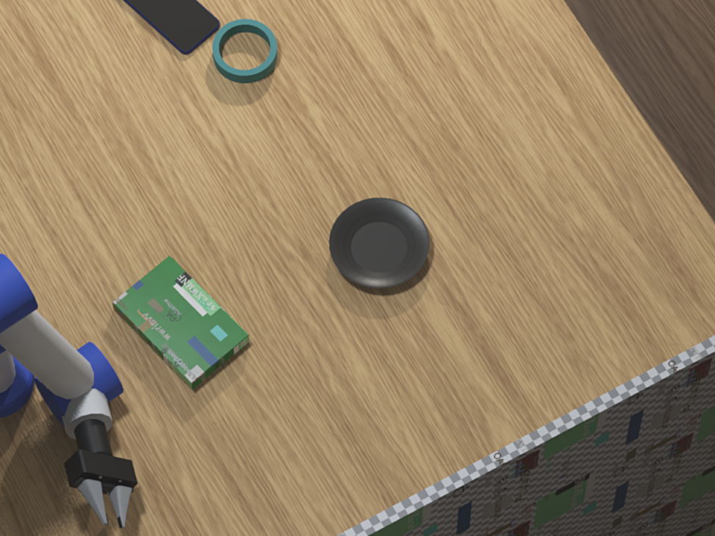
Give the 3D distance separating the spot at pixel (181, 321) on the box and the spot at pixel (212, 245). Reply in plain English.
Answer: A string stretched from the spot at pixel (181, 321) on the box to the spot at pixel (212, 245) would measure 0.14 meters.
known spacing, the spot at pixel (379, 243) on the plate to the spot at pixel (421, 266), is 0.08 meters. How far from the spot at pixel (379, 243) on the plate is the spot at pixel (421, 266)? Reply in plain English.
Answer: The direct distance between the spot at pixel (379, 243) on the plate and the spot at pixel (421, 266) works out to 0.08 meters.
